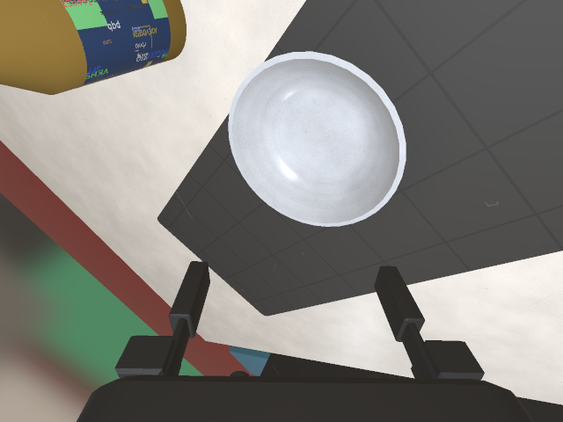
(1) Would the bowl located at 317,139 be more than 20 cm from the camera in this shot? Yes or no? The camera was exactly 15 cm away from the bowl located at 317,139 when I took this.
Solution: no
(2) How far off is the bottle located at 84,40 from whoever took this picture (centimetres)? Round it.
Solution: 11 cm
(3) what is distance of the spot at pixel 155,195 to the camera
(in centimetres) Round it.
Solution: 27 cm
